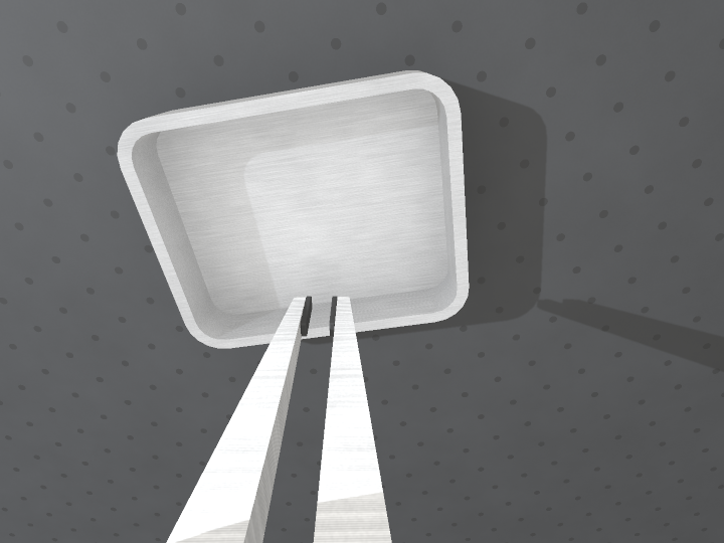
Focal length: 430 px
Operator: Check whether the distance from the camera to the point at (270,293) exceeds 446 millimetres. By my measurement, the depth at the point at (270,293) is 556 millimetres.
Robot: yes
